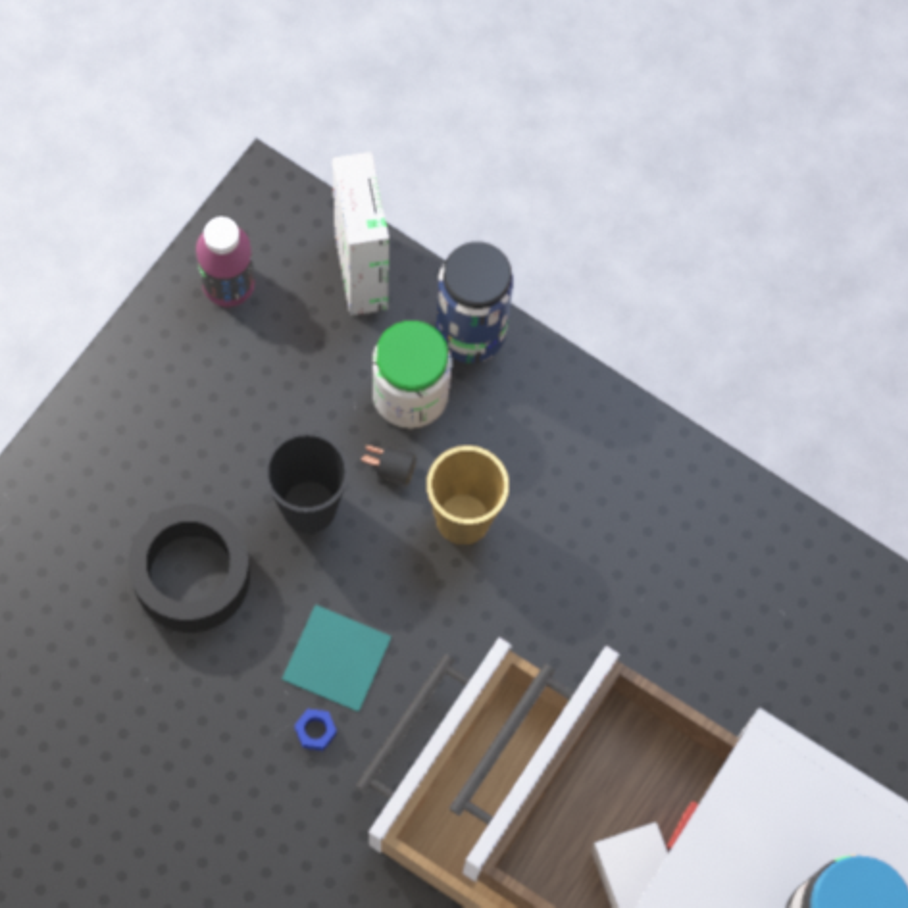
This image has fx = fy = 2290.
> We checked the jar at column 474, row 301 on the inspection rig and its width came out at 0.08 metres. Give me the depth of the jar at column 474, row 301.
2.62 metres
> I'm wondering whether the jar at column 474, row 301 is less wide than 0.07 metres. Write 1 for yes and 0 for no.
0
